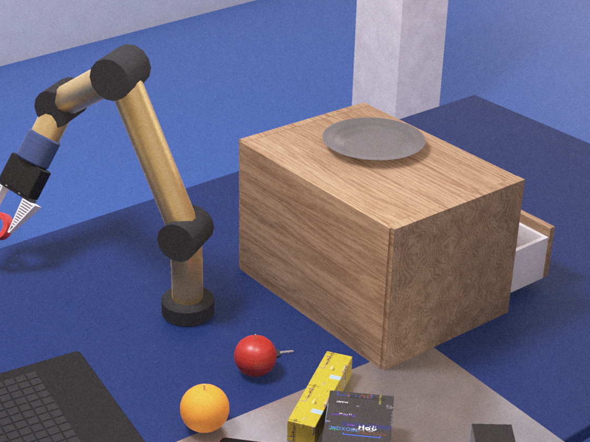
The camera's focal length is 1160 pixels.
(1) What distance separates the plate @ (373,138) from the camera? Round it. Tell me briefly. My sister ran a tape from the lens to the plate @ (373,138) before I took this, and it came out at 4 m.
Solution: 4 m.
